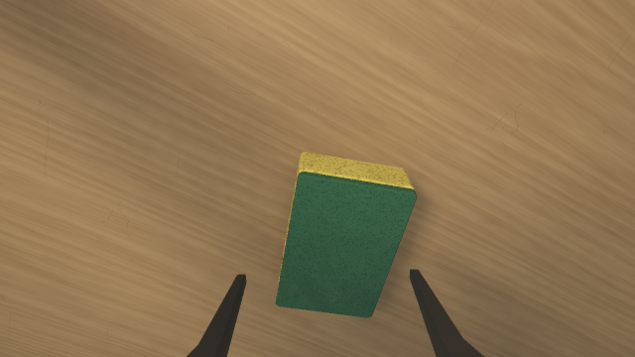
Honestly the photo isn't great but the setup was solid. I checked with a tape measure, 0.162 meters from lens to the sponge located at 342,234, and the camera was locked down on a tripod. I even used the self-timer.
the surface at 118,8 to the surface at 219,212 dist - 0.101 meters
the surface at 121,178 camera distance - 0.177 meters
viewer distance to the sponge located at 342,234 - 0.162 meters
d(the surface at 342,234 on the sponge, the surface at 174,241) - 0.097 meters
